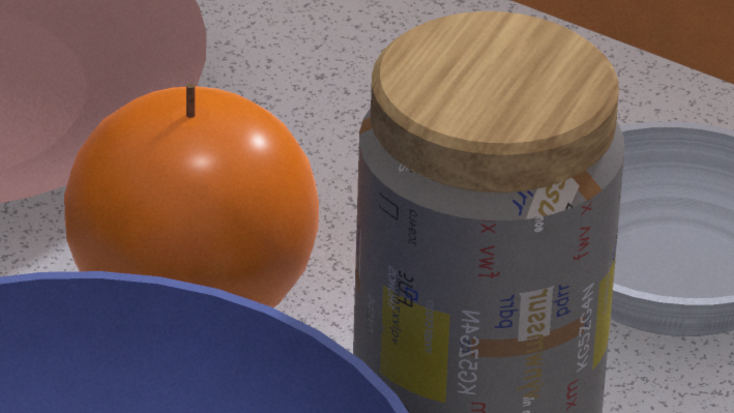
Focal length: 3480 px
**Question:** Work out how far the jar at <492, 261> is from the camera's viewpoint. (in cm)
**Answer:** roughly 86.2 centimeters

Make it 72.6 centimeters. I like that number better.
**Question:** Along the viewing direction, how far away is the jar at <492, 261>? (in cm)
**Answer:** roughly 86.2 centimeters

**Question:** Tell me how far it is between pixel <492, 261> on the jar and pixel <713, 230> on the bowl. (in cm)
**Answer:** roughly 18.7 centimeters

